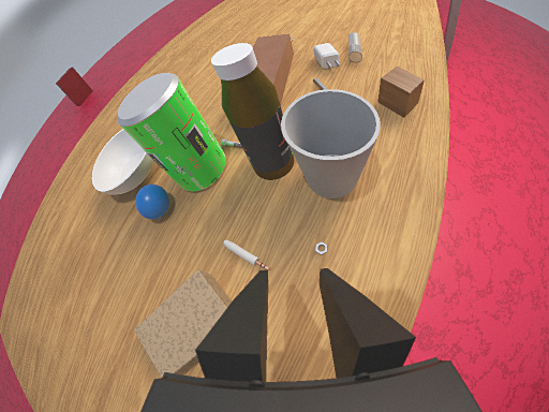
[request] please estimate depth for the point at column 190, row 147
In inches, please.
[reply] 8.4 inches
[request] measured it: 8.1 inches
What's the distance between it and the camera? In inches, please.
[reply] 8.1 inches
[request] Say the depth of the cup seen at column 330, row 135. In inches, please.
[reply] 8.7 inches
